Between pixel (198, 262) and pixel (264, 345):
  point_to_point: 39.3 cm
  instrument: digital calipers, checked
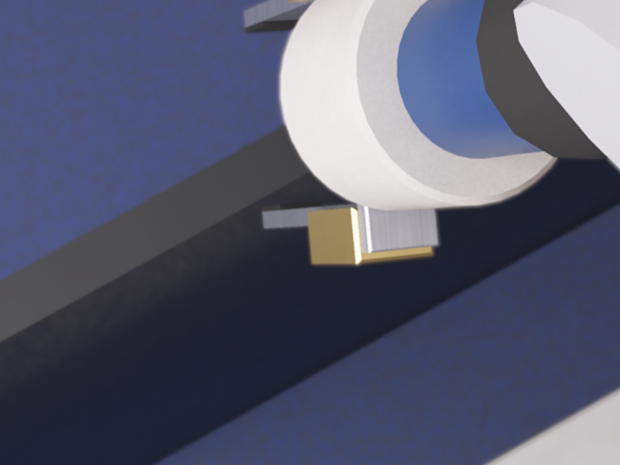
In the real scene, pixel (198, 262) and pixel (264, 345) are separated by 39.3 cm, point to point.
